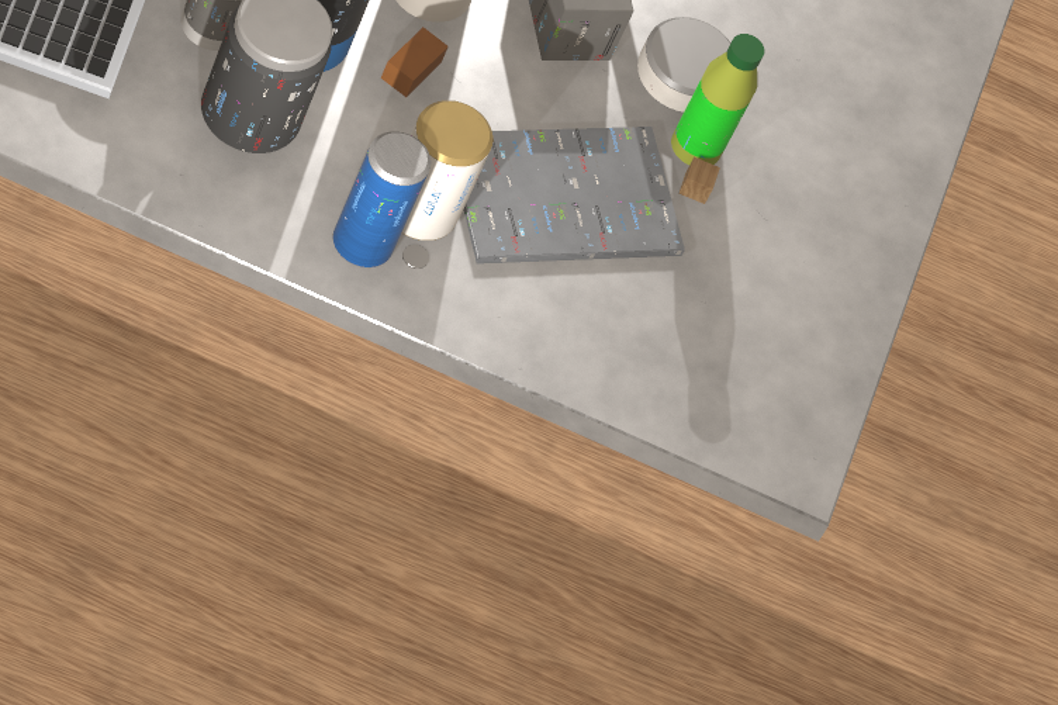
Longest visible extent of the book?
18 centimeters.
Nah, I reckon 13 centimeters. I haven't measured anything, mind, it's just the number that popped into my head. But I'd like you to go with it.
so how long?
18 centimeters.
